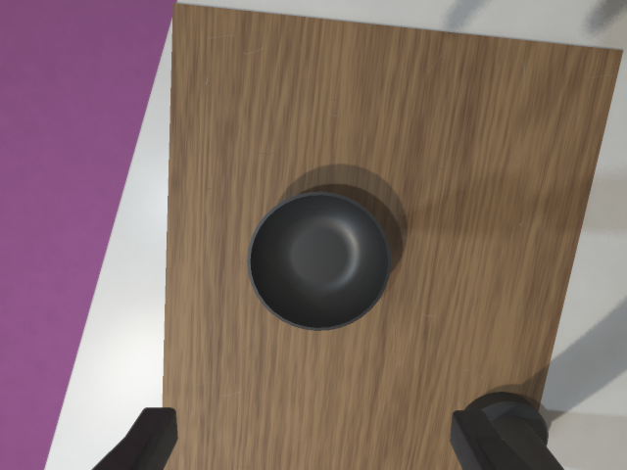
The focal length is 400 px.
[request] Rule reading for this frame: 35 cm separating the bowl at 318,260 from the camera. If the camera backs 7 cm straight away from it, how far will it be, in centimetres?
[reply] 42
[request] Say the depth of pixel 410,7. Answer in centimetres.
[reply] 31
